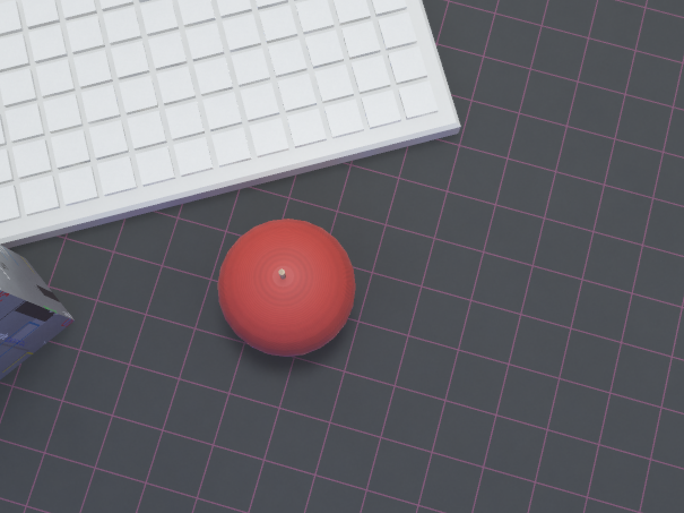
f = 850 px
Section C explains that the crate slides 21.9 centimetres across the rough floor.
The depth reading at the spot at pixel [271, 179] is 42.5 centimetres.
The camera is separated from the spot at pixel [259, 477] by 40.1 centimetres.
